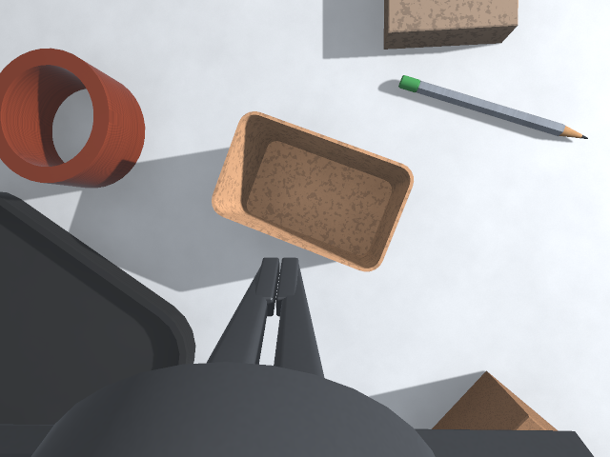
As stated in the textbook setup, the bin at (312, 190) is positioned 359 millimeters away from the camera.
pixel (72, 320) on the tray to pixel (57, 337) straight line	28 millimeters
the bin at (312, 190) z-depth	359 millimeters
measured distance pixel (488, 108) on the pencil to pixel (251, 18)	254 millimeters
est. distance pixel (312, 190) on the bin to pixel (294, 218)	34 millimeters
